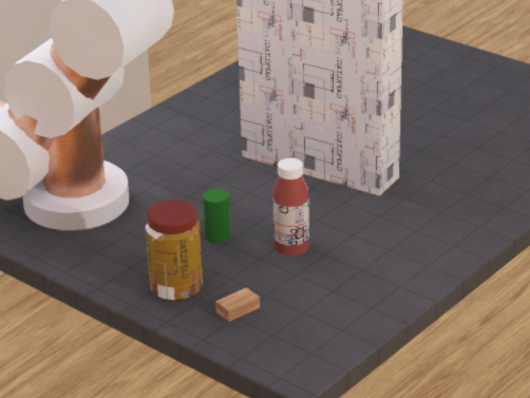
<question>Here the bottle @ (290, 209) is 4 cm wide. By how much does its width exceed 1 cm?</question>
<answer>Going by the figure you gave, it's 3 cm.</answer>
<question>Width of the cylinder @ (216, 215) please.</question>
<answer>The width of the cylinder @ (216, 215) is 3 cm.</answer>
